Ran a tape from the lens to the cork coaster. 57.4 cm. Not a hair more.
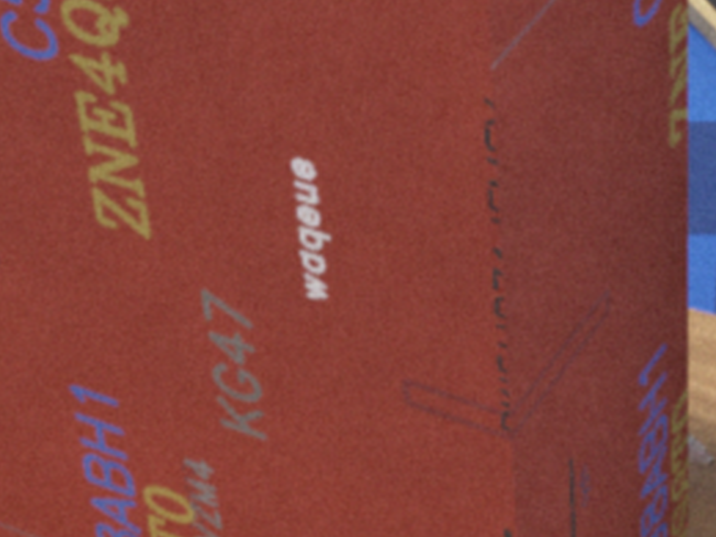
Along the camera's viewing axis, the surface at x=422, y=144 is 38.4 cm out.
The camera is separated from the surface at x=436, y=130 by 38.1 cm.
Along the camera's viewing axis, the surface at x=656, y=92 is 42.2 cm out.
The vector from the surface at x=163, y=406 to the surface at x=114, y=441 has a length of 1.6 cm.
